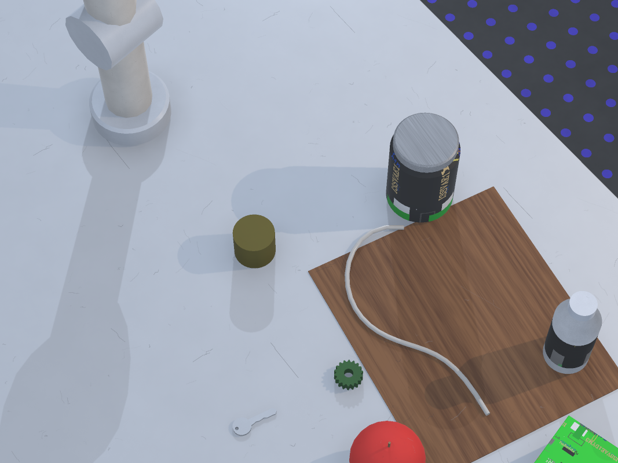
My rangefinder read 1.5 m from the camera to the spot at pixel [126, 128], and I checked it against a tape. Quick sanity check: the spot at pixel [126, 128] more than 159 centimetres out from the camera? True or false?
false
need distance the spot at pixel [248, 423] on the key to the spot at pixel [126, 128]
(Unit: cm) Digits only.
34
